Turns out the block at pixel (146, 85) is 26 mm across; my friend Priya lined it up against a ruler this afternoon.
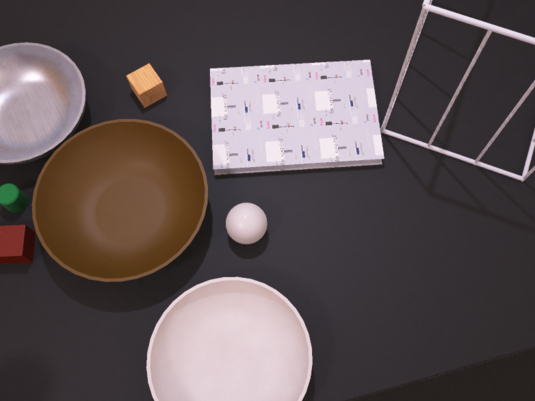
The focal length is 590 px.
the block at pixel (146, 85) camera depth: 523 mm
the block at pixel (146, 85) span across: 26 mm
